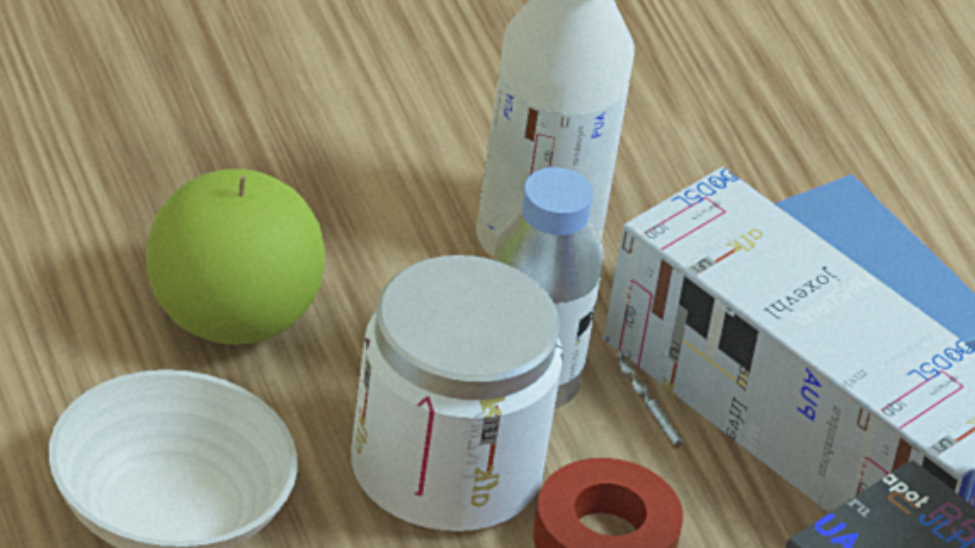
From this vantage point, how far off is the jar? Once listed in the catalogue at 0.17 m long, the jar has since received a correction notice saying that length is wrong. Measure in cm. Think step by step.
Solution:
True size: about 11.9 cm
Opposite edges: (433, 528), (478, 258)
Apparent size = sqrt((478 - 433)^2 + (528 - 258)^2) = 274 px
Focal length: about 4090 px
Depth = focal length * true size / apparent size = 4090 * 11.9 / 274 = 177.6 cm
